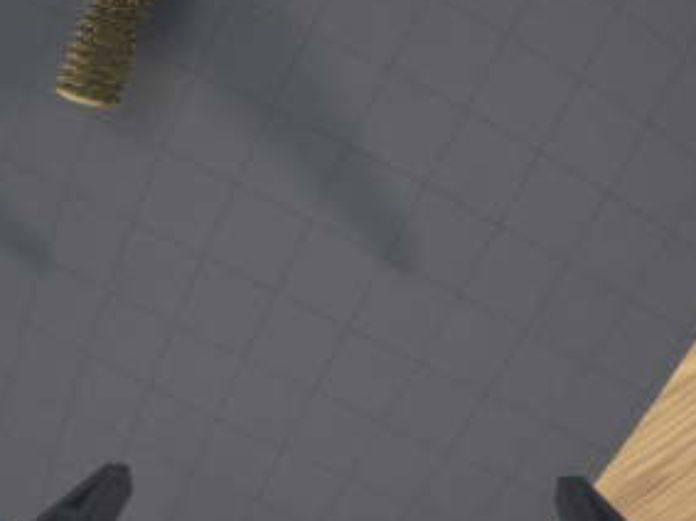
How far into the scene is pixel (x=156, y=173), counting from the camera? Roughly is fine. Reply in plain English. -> Pixel (x=156, y=173) is at a depth of 20 cm.
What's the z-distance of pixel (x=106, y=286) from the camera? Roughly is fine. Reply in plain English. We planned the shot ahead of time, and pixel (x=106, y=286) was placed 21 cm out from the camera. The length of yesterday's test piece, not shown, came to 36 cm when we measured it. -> Along the camera's viewing axis, pixel (x=106, y=286) is 21 cm out.
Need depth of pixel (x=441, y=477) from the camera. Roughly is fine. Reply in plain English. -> The z-distance from the camera to pixel (x=441, y=477) is 22 cm.
